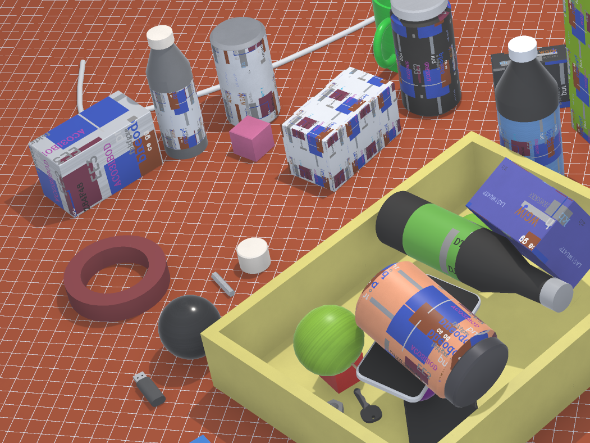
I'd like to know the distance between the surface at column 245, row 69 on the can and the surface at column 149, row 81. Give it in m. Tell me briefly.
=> approx 0.11 m
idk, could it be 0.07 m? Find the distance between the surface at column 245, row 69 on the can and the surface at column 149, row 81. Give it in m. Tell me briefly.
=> Close to 0.11 m.
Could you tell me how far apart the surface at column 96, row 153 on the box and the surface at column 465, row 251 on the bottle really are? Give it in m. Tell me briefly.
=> Estimated: 0.49 m.
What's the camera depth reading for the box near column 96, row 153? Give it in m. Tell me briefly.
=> It's 2.13 m away.
